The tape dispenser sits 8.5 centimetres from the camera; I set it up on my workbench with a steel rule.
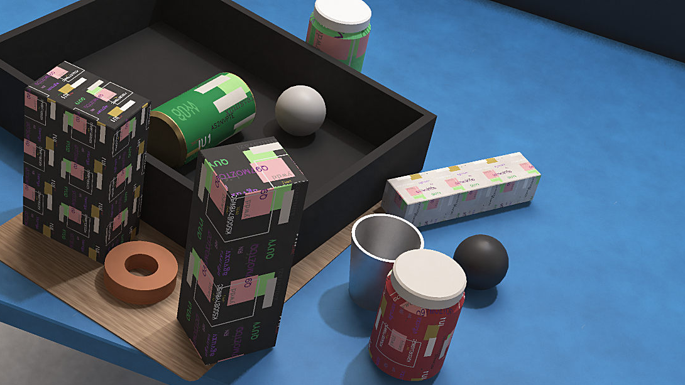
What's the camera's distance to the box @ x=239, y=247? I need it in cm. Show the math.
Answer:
True size ≈ 9.6 cm
Edges: (186, 243), (293, 257)
Size in the image = √((293 - 186)² + (257 - 243)²) = 108 px
Focal length ≈ 1270 px
Distance from the camera = focal length × true size / size in the image = 1270 × 9.6 / 108 = 112.9 cm
